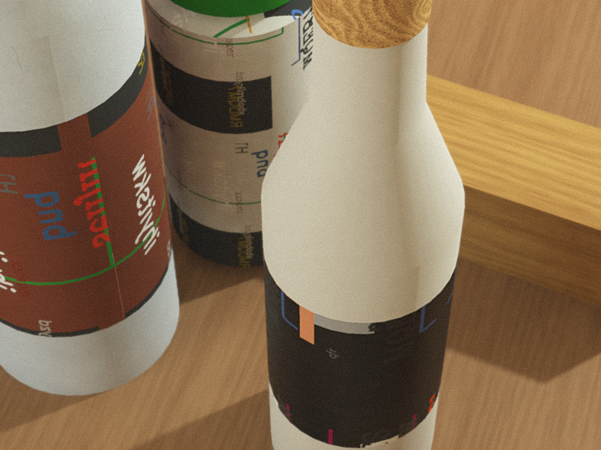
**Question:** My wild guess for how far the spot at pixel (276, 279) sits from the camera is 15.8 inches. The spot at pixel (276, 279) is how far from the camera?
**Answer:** 17 inches

